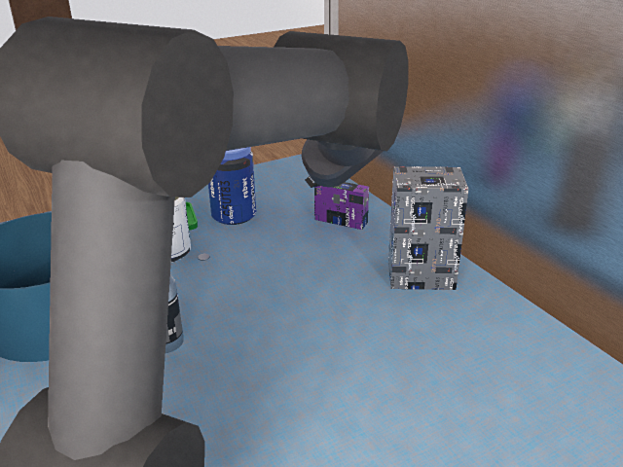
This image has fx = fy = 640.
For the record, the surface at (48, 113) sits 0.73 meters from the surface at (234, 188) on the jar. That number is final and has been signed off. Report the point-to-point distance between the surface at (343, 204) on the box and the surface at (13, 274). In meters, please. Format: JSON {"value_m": 0.532}
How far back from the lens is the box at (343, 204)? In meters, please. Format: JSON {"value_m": 1.101}
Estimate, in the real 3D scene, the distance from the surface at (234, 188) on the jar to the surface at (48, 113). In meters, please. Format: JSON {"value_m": 0.73}
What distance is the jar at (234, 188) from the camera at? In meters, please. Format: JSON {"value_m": 1.089}
